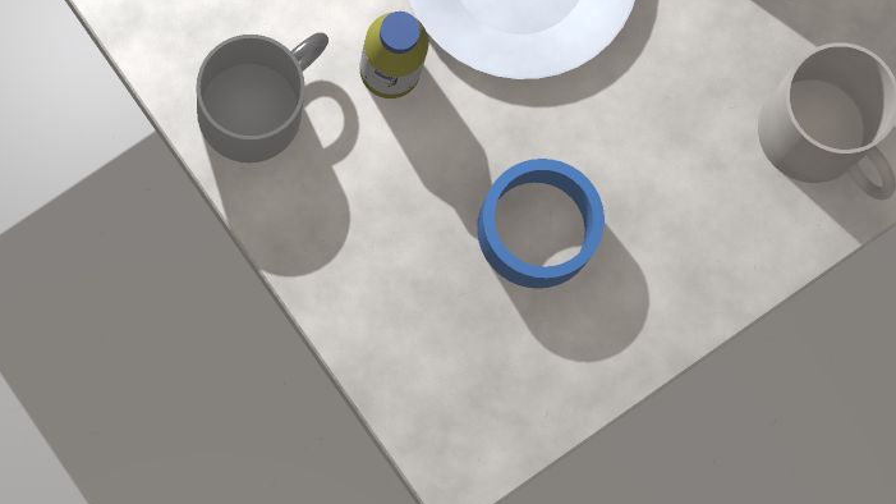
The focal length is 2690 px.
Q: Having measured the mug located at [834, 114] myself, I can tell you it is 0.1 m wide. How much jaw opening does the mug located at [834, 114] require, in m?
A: 0.1
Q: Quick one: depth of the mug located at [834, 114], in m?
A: 2.1
